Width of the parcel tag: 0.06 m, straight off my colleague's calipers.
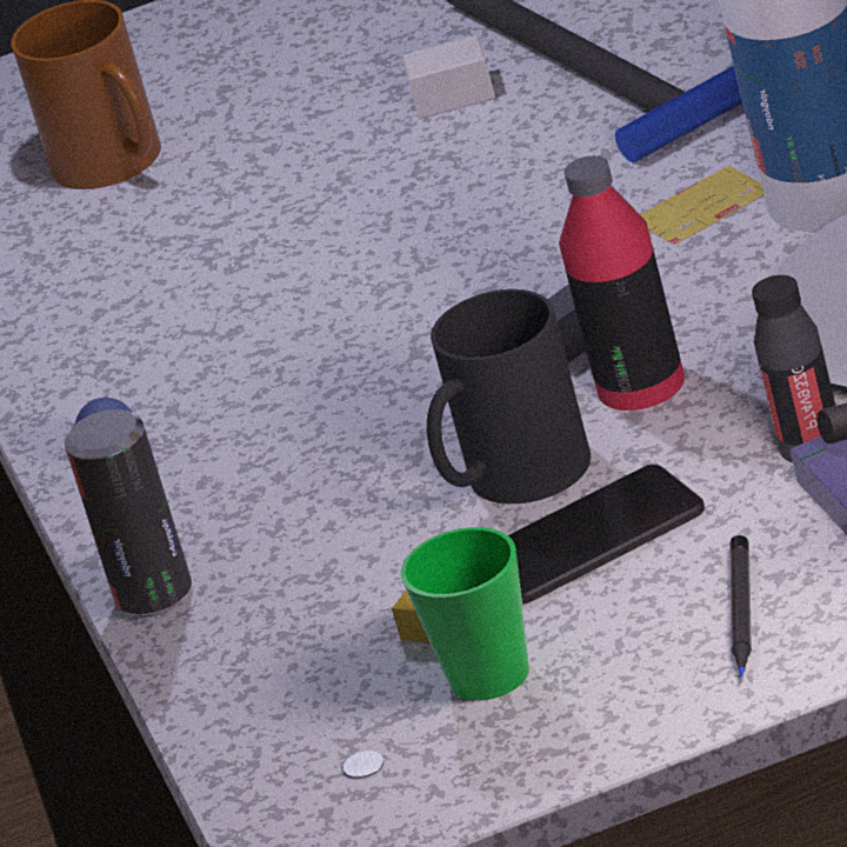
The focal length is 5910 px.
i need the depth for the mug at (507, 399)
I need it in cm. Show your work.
Physical span: about 10.0 cm
Endpoints: (427, 418), (570, 381)
Span in the image = sqrt((570 - 427)^2 + (418 - 381)^2) = 148 px
Depth = focal length * physical span / span in the image = 5910 * 10.0 / 148 = 399.3 cm
